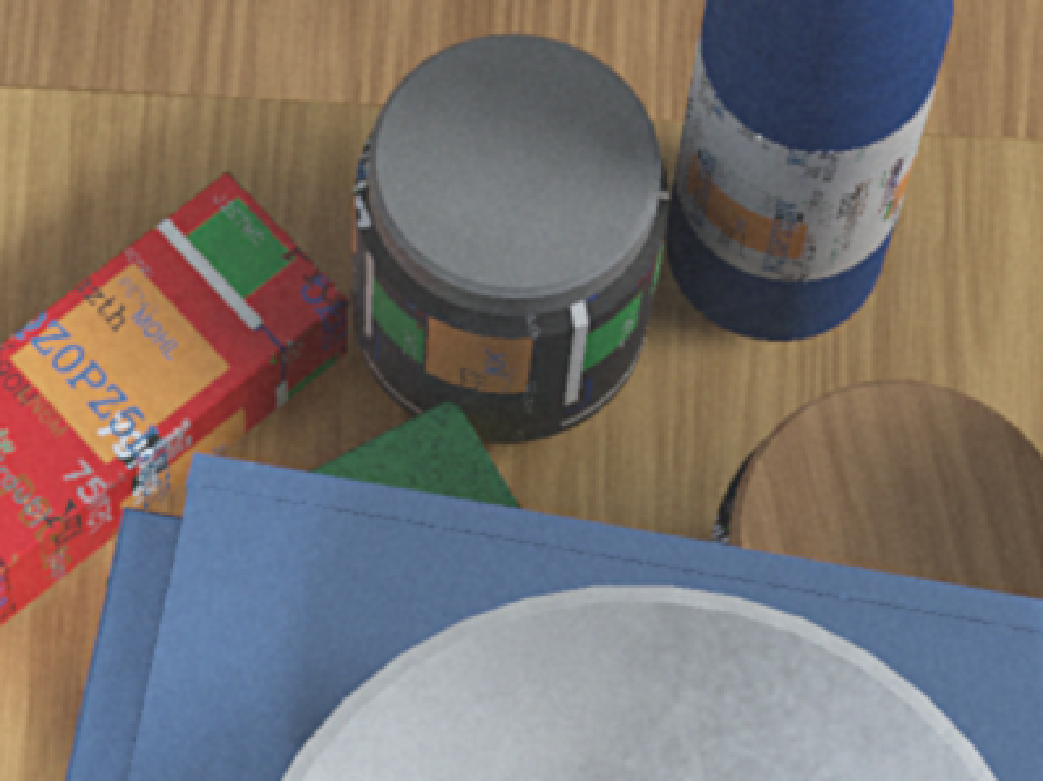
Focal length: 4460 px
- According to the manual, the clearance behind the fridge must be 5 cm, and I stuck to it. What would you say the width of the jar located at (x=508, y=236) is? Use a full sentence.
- The true width of the jar located at (x=508, y=236) is 7.8 cm.
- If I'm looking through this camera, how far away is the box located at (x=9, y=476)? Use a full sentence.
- The distance between the lens and the box located at (x=9, y=476) is 114.2 cm.
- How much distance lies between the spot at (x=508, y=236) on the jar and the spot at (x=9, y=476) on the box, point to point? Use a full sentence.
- As the crow flies, the spot at (x=508, y=236) on the jar to the spot at (x=9, y=476) on the box is 14.5 cm.
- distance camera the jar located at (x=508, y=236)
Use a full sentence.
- The camera is separated from the jar located at (x=508, y=236) by 110.5 cm.
